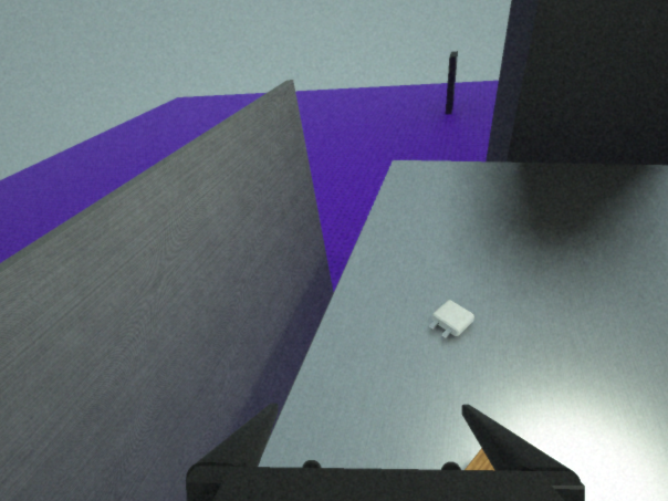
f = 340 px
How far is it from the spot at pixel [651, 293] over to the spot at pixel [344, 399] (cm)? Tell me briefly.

It's about 47.8 cm.

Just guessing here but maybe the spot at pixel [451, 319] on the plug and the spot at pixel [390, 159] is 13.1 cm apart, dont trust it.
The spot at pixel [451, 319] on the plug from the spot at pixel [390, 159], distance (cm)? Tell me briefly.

Straight line: 233.3 cm.

